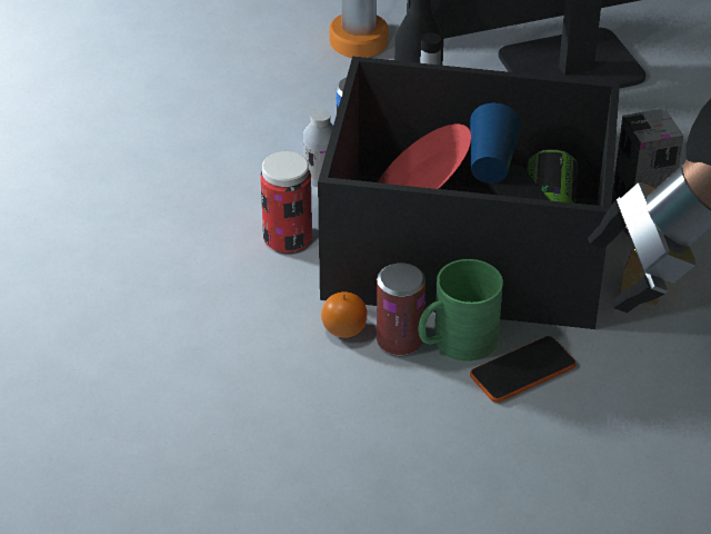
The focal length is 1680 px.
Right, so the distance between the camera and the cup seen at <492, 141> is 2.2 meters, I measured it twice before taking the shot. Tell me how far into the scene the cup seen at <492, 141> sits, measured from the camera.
2.2 meters
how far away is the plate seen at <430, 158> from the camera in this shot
Approx. 2.31 meters
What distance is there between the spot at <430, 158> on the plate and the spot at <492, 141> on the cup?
Approx. 0.14 meters
